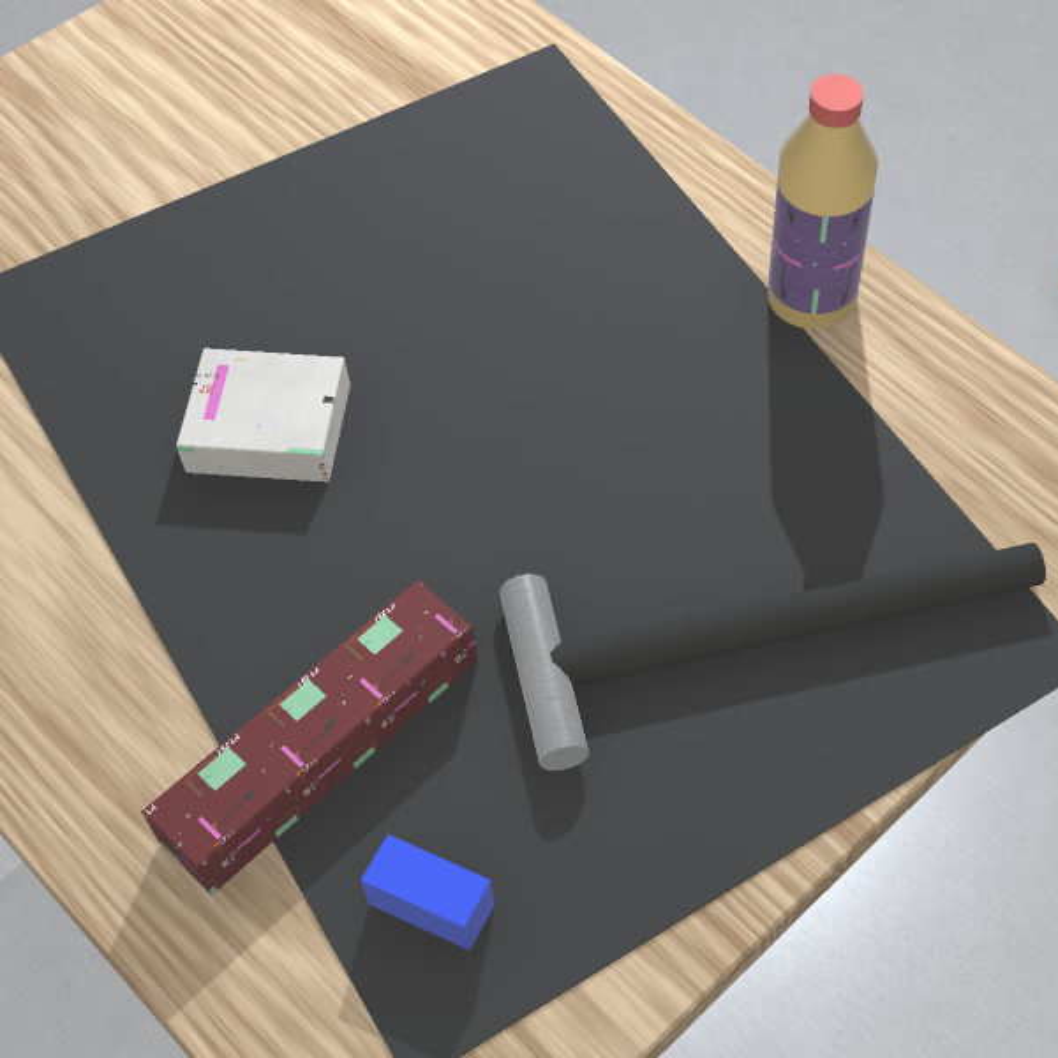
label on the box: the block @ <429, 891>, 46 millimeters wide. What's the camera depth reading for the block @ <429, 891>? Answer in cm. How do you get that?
Physical size ≈ 4.6 cm, as given
Endpoints: (413, 923), (442, 858)
Apparent size = √((442 − 413)² + (923 − 858)²) = 71 px
Focal length ≈ 1750 px
Depth = focal length × physical size / apparent size = 1750 × 4.6 / 71 = 113.4 cm
